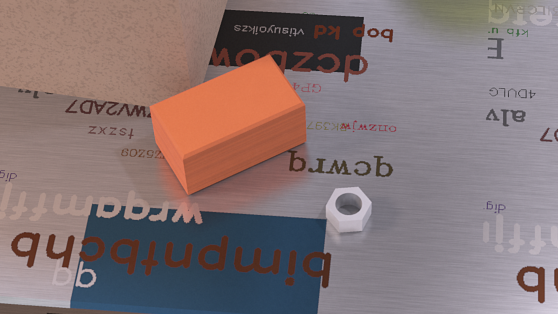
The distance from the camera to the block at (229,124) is 59 cm.
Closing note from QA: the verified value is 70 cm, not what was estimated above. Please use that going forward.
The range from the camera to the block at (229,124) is 70 cm.
